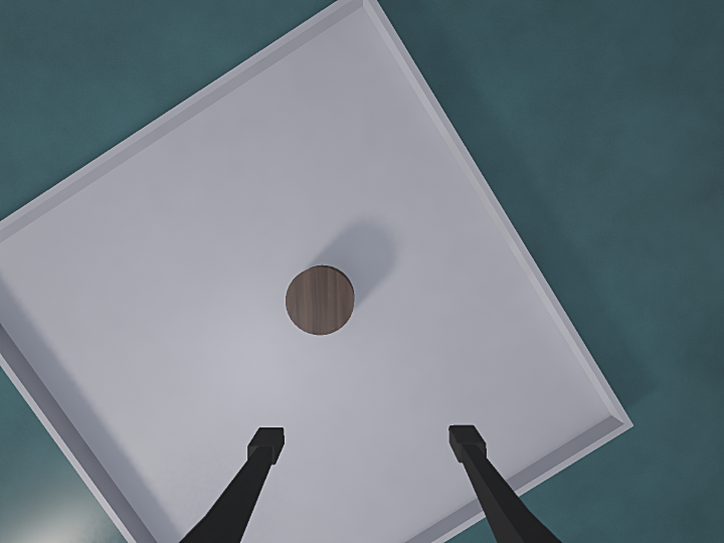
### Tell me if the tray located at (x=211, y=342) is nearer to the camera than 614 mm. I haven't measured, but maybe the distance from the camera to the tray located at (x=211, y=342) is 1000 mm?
yes

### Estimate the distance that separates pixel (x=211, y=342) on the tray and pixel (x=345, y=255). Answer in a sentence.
The distance is about 98 mm.

